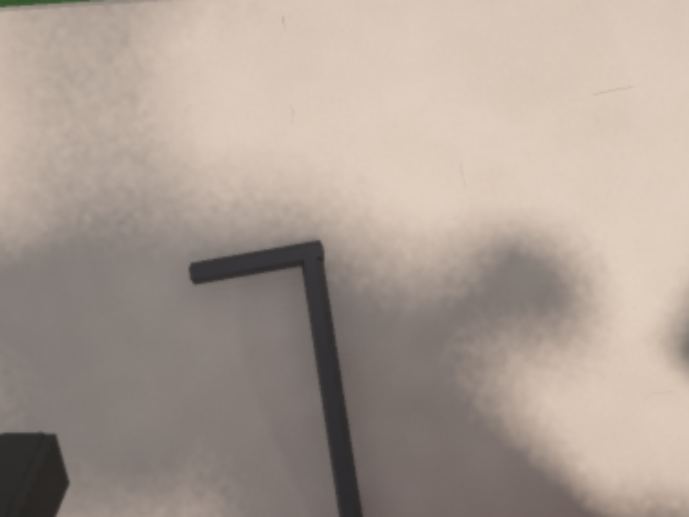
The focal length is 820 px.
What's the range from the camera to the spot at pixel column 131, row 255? Approx. 0.202m.
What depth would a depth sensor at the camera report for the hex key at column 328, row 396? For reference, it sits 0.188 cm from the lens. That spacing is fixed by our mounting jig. Roughly 0.188m. The 0.188 cm figure must have the wrong number or unit.
